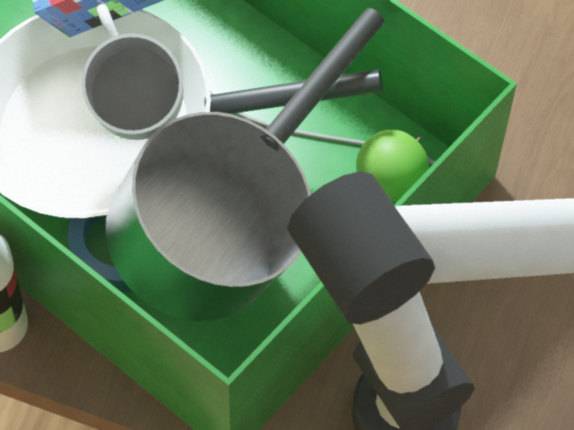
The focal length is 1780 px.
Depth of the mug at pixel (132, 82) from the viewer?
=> 1.67 meters
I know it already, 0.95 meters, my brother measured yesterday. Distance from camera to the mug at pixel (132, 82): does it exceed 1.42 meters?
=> No
